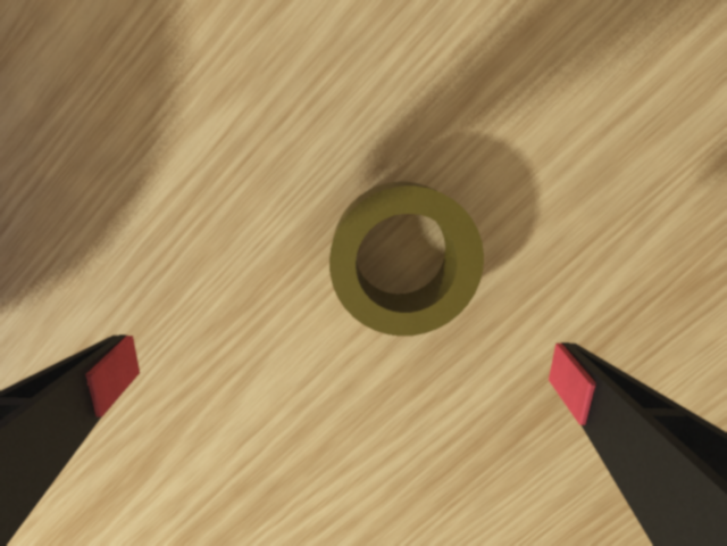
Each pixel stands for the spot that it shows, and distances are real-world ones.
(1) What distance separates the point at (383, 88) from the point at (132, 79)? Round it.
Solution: around 3 inches
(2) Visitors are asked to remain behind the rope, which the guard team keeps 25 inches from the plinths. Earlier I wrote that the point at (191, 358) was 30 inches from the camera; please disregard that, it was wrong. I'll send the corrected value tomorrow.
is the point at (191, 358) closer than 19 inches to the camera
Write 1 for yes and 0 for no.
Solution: 1
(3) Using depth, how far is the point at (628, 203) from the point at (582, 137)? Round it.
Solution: around 1 inch
